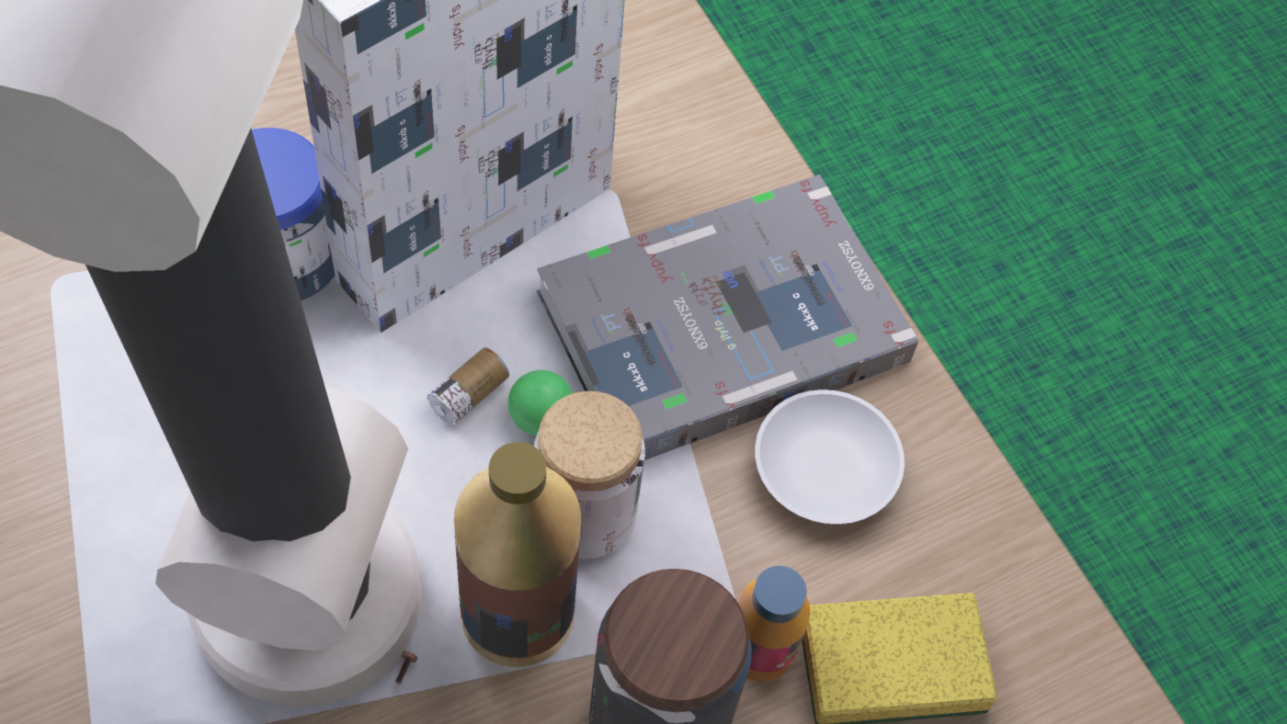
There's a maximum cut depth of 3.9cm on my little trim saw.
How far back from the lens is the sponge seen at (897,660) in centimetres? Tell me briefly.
In camera coordinates, the sponge seen at (897,660) has a depth of 105cm.
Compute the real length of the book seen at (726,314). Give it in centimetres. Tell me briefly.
The span of the book seen at (726,314) along its longest direction is 22cm.
